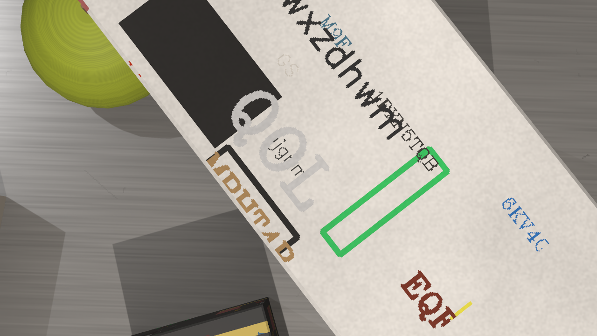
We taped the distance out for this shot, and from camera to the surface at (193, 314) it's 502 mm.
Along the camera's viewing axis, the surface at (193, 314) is 502 mm out.
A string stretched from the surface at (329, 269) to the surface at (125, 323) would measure 308 mm.
